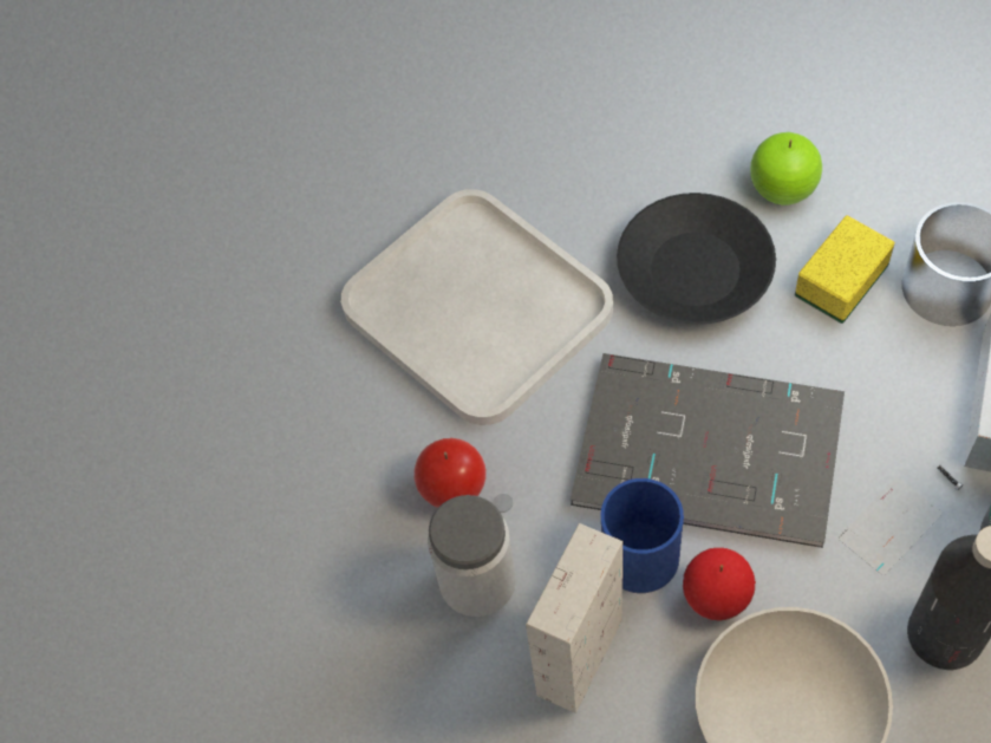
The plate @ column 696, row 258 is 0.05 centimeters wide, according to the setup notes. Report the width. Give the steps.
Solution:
0.05 centimeters can't be right, so I'll go by the picture.
Distance from the camera ≈ 145.0 cm
Opposite edges: (617, 258), (775, 258)
Size in pixels = 775 - 617 = 158 px
Focal length ≈ 1470 px
Actual size = distance from the camera · size in pixels / focal length = 145.0 · 158 / 1470 = 15.6 cm
